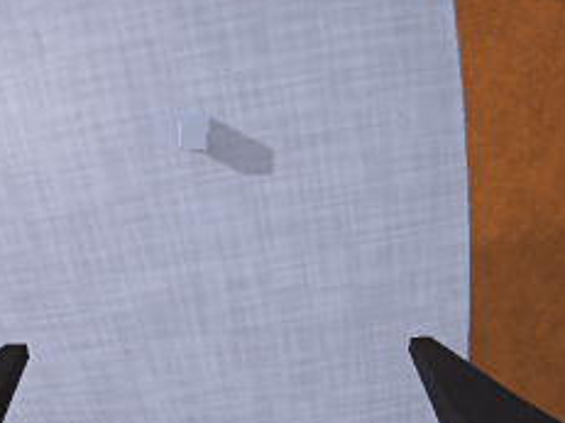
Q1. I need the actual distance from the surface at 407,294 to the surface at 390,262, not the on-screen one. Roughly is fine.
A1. Measured point to point, the surface at 407,294 and the surface at 390,262 are 1 inch apart.

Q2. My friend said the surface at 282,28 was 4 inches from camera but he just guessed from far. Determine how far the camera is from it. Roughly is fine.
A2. In camera coordinates, the surface at 282,28 has a depth of 13 inches.

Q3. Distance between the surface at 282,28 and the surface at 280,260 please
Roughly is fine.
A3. A straight line from the surface at 282,28 to the surface at 280,260 would be 6 inches long.

